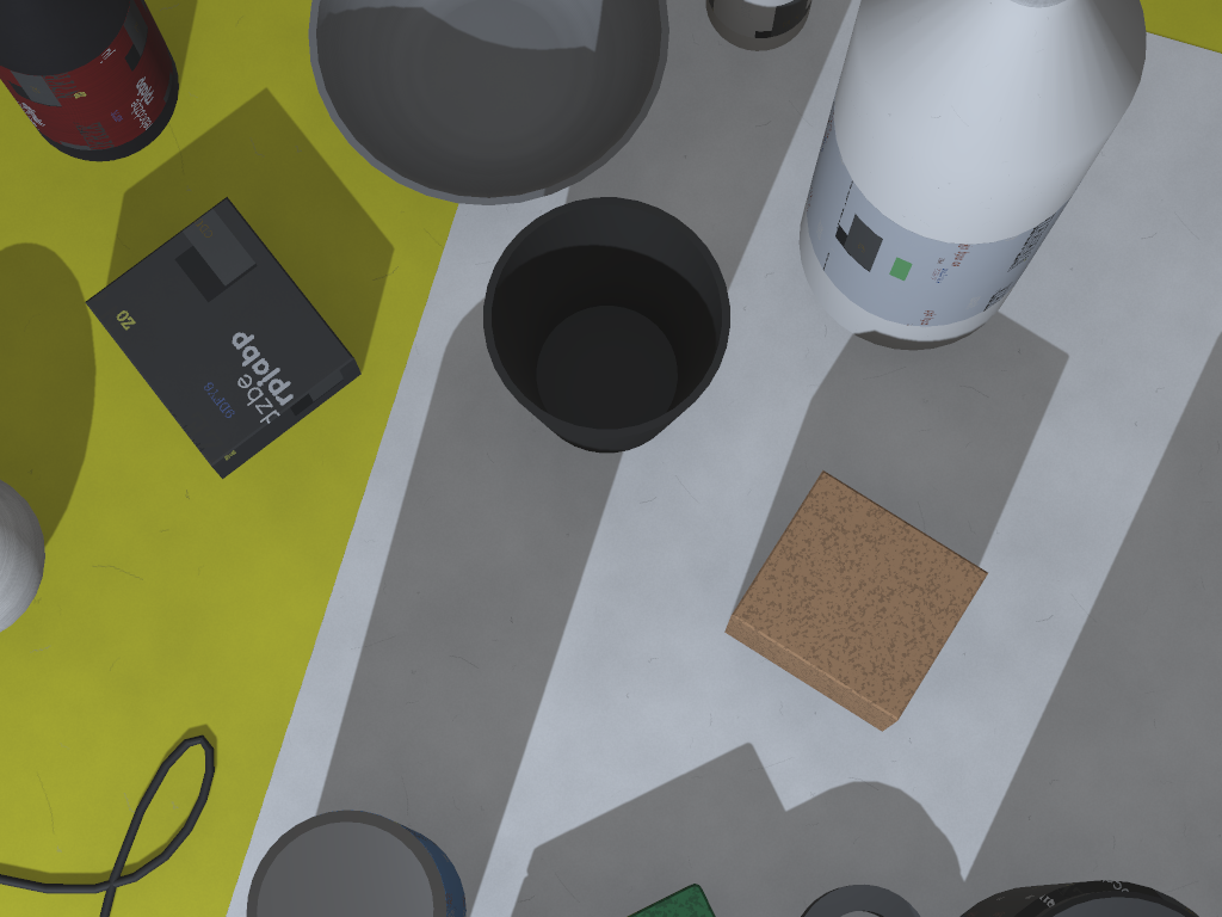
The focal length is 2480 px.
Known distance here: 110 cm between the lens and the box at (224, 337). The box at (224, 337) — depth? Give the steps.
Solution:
Distance ≈ 110.0 cm (given)
There's nothing to calculate: the depth is 110.0 cm.
